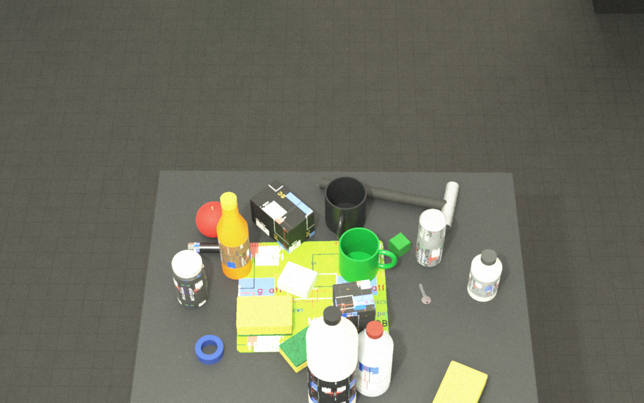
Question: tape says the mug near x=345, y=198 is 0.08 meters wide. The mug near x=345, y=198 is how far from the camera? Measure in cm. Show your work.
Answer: Real span: about 8.0 cm (your figure)
Edge pixels: (325, 208), (365, 207)
Span in the image = sqrt((365 - 325)^2 + (208 - 207)^2) = 40 px
Focal length: about 1100 px
Distance from the camera = focal length * real span / span in the image = 1100 * 8.0 / 40 = 220.0 cm
